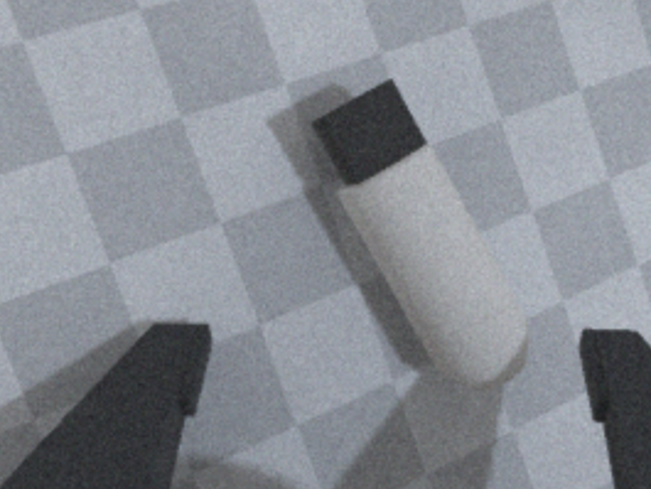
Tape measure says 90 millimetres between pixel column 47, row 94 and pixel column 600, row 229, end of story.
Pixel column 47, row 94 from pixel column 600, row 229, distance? 90 millimetres
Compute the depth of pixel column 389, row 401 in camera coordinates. 131 millimetres
